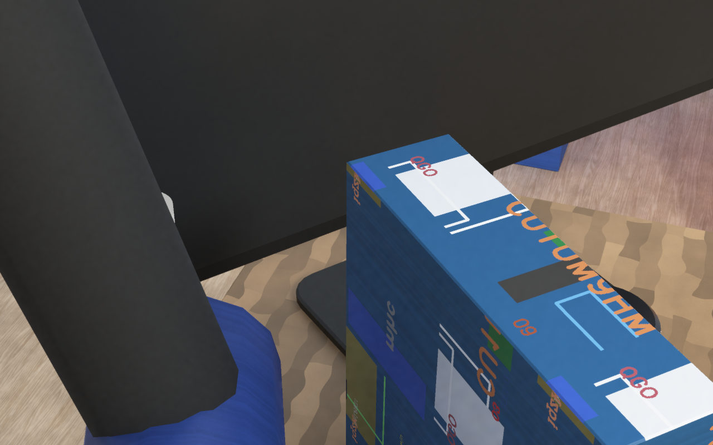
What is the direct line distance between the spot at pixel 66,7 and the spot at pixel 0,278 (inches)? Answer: about 68.2 inches
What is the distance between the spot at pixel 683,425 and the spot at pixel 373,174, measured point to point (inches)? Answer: about 7.3 inches
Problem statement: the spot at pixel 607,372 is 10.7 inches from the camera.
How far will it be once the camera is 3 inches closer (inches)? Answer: 7.7 inches
